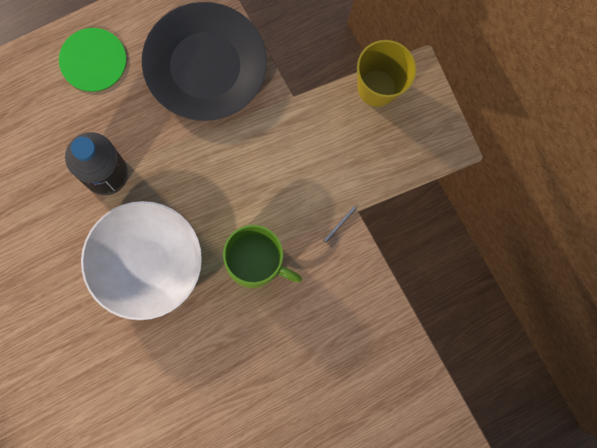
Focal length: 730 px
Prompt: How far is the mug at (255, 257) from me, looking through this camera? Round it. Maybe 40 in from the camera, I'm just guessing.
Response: 44 in

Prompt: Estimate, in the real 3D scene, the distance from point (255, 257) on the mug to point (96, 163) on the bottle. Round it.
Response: 11 in

